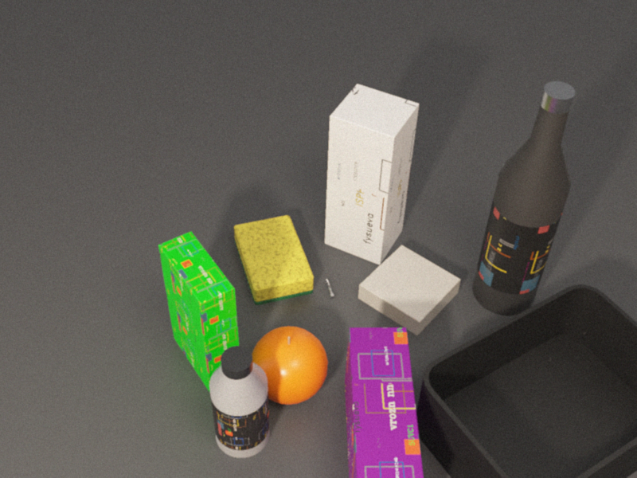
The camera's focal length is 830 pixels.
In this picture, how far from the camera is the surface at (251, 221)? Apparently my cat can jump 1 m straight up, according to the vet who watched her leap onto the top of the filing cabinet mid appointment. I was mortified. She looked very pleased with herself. 1.101 m
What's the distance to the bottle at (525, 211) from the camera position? 0.878 m
